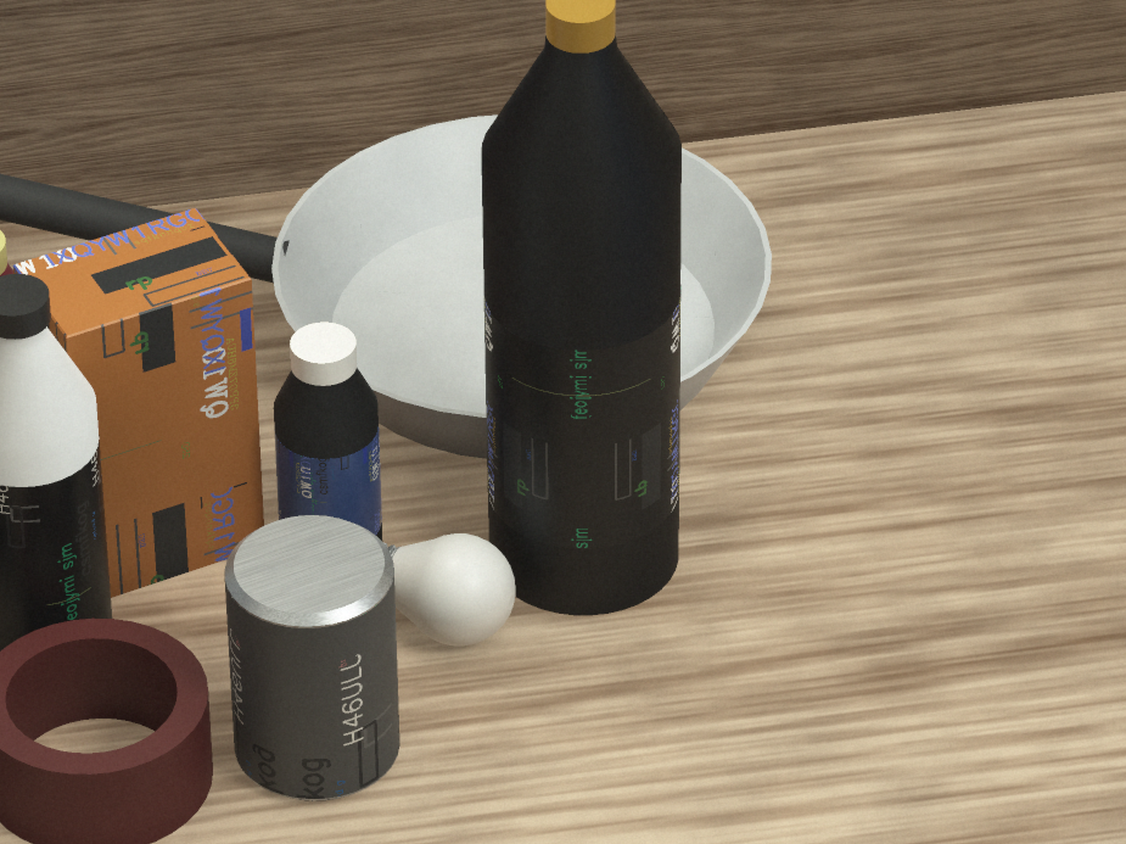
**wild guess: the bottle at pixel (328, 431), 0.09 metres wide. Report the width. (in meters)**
~0.05 metres

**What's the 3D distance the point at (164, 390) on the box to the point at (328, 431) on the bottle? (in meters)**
~0.08 metres

